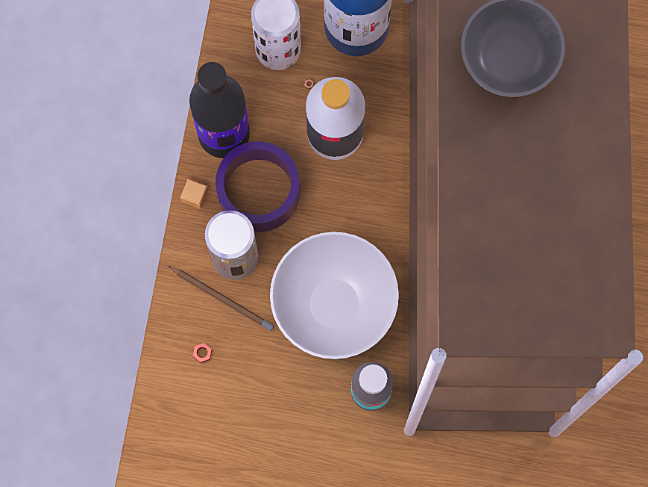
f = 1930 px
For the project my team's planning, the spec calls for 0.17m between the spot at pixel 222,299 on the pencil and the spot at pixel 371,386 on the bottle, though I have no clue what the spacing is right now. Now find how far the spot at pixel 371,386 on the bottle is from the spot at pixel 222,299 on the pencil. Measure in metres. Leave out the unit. 0.22
